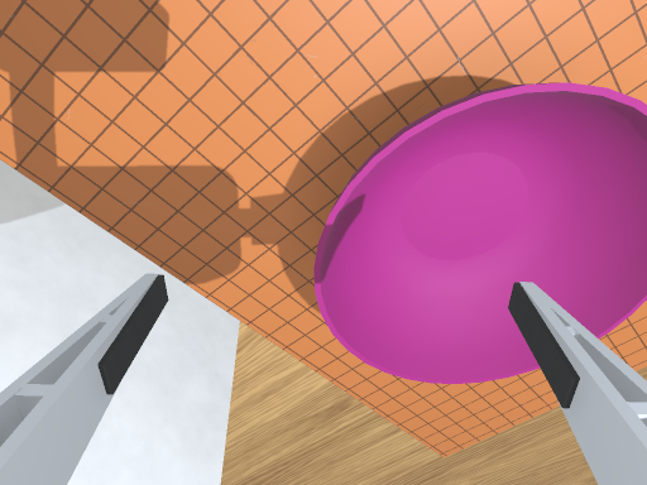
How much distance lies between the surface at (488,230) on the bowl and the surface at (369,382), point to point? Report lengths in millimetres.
approximately 159 mm

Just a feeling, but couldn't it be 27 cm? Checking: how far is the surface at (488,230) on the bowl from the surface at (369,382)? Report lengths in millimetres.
approximately 159 mm

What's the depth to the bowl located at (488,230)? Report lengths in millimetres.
approximately 267 mm

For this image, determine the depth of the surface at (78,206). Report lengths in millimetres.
approximately 245 mm

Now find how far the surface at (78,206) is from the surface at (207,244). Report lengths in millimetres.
approximately 71 mm

